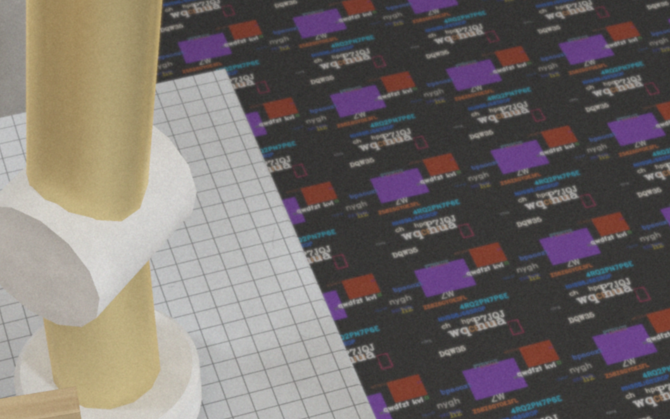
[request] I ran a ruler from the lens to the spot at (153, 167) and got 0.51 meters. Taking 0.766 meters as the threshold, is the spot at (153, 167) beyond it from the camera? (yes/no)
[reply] no
